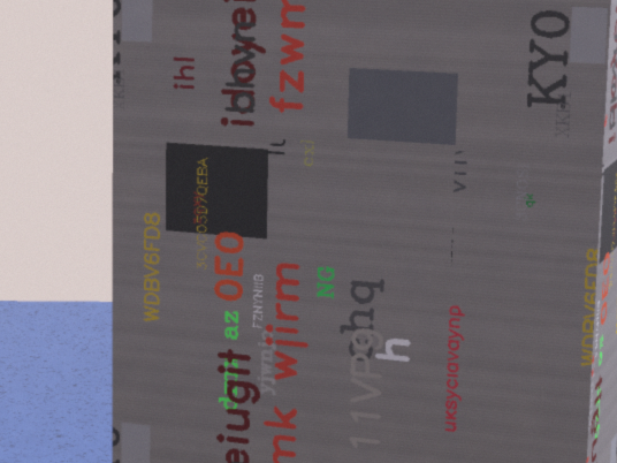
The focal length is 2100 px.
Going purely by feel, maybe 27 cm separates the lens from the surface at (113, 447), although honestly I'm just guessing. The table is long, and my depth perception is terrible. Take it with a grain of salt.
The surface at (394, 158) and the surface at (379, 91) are 0.9 cm apart.
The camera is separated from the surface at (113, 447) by 28.9 cm.
